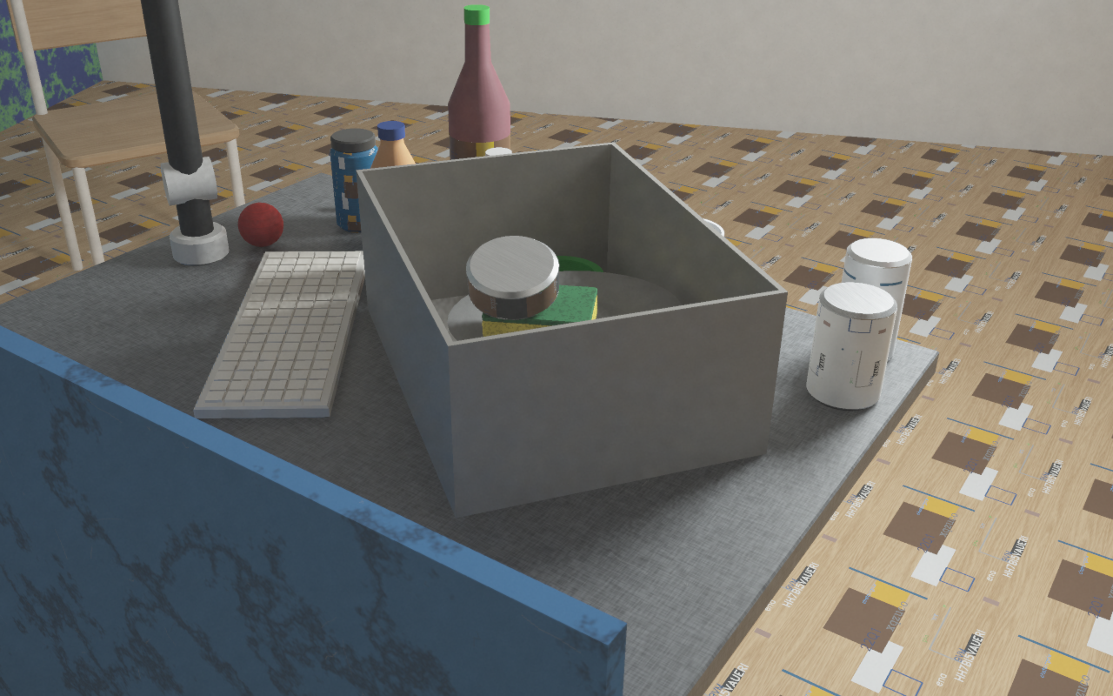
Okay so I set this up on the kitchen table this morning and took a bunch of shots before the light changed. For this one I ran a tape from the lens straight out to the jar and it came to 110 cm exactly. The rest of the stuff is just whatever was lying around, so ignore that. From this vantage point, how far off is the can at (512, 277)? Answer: 77.5 cm
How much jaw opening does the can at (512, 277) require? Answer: 6.5 cm
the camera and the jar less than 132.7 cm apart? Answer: Yes
